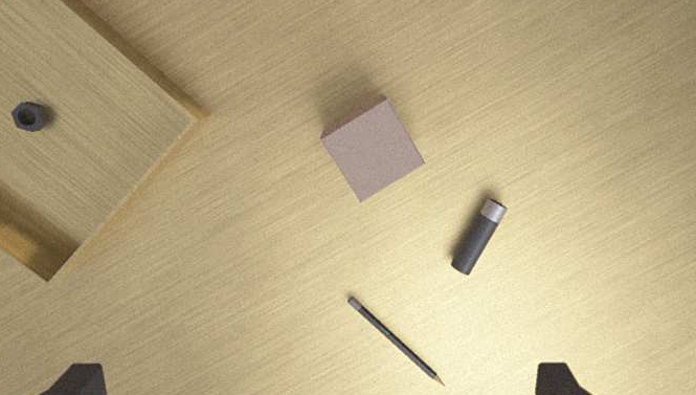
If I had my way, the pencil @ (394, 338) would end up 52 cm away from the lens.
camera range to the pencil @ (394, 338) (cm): 43.8
